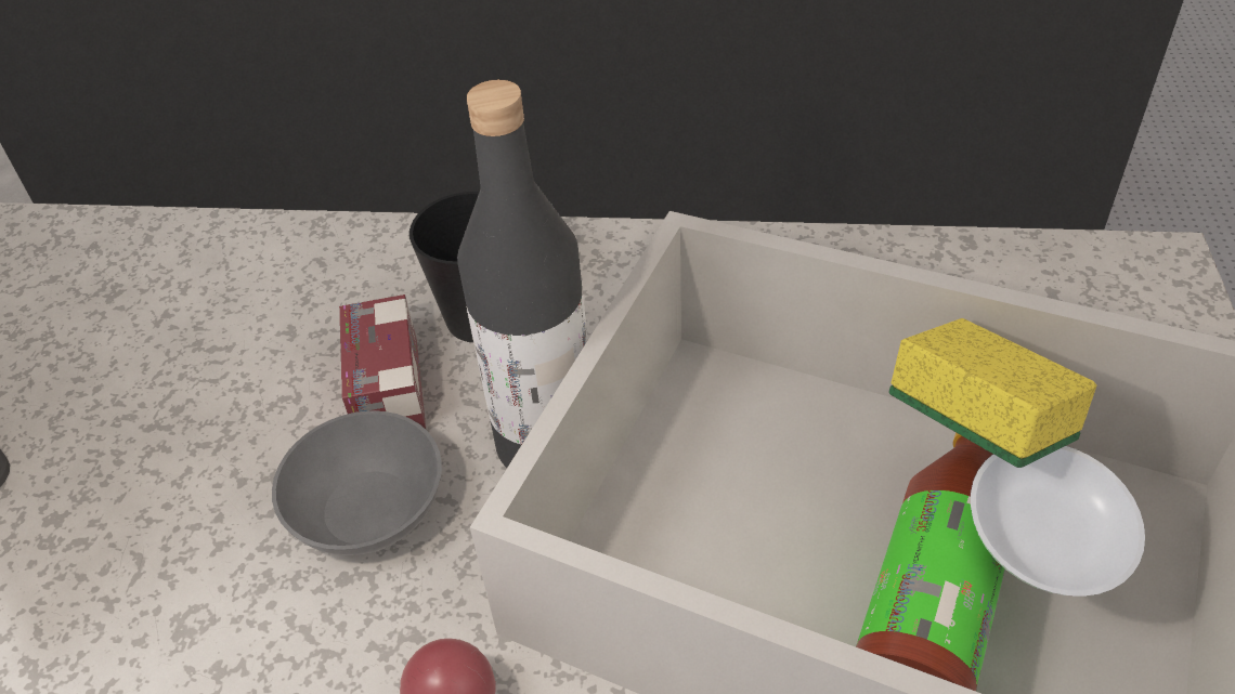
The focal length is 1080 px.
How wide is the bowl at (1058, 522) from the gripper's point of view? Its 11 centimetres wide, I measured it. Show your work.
Actual size ≈ 11.0 cm (your figure)
Answer: 11.0 cm
